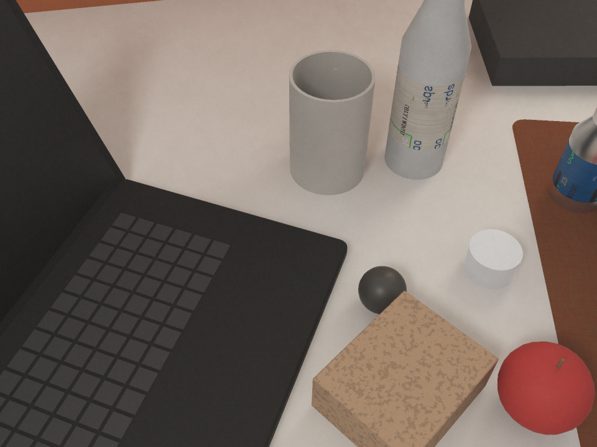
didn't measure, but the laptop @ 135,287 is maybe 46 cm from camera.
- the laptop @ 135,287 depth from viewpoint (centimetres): 52.8
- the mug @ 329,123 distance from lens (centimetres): 54.7
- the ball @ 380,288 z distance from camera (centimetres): 49.8
